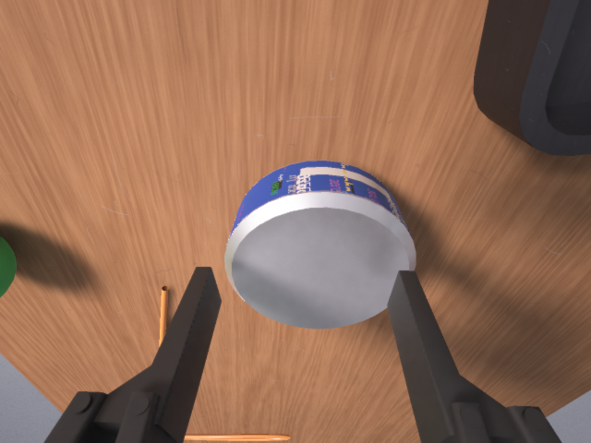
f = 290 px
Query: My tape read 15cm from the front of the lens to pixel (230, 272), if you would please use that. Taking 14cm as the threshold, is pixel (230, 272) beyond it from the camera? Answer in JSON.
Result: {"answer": true}
